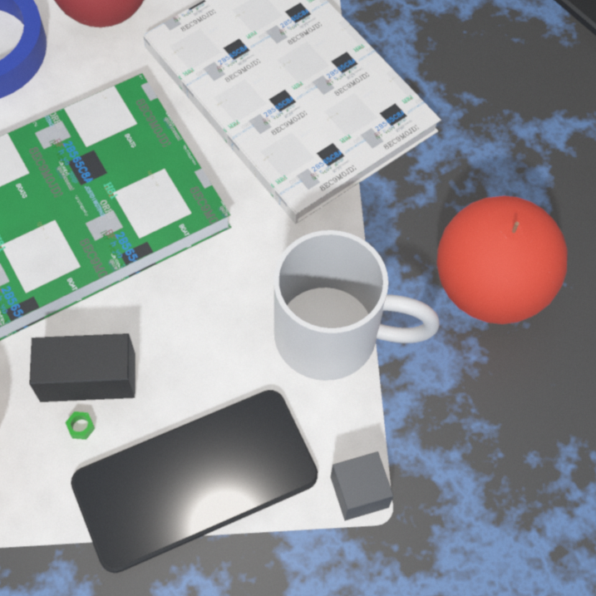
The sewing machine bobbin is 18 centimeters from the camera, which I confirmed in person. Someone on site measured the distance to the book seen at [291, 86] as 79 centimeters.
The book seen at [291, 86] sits 79 centimeters from the camera.
